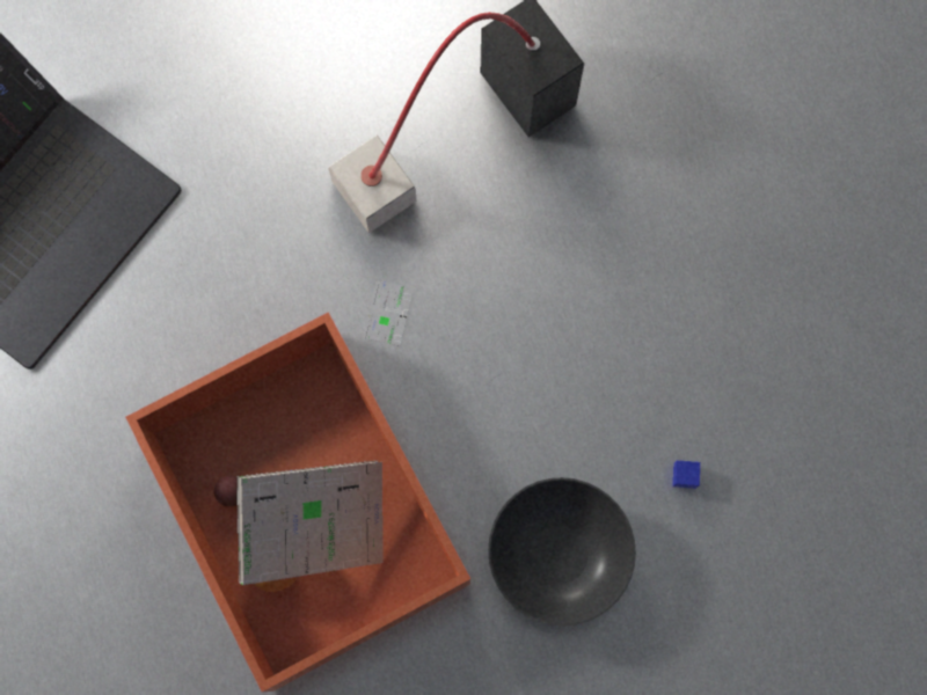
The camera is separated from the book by 2 m.
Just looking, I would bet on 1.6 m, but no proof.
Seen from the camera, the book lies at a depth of 2 m.
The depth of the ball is 2 m.
